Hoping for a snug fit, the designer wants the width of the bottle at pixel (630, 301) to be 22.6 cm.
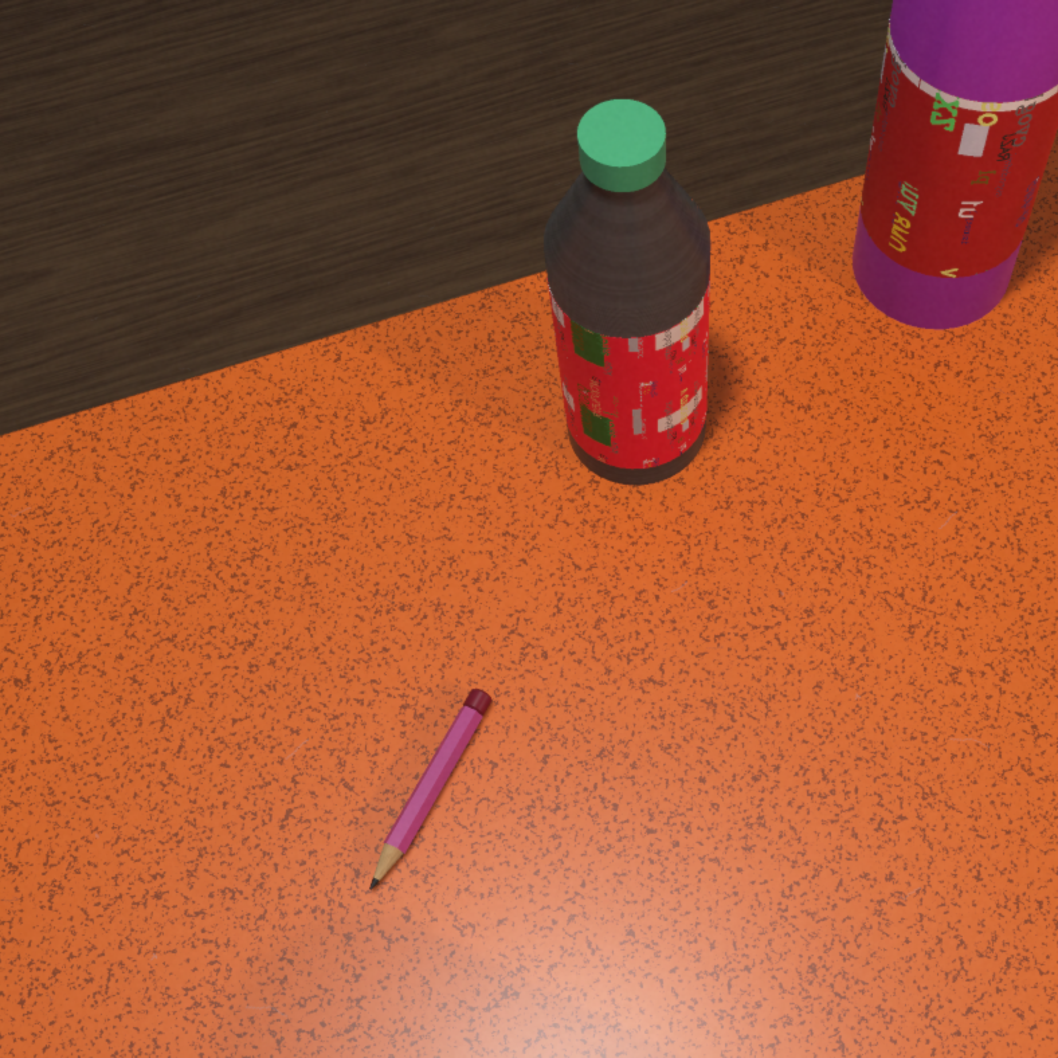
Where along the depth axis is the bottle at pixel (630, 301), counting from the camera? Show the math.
Actual size ≈ 6.0 cm
Edge pixels: (549, 292), (709, 292)
Size in the image = 709 − 549 = 160 px
Focal length ≈ 1520 px
Depth = focal length × actual size ÷ size in the image = 1520 × 6.0 ÷ 160 = 57.0 cm
